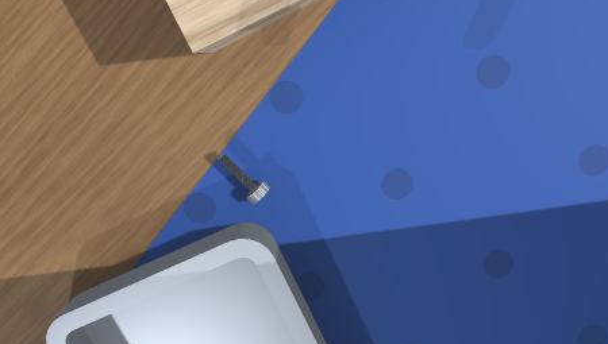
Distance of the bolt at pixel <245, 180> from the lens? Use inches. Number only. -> 7.9
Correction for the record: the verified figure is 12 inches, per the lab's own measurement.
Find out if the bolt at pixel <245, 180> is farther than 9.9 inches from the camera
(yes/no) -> yes
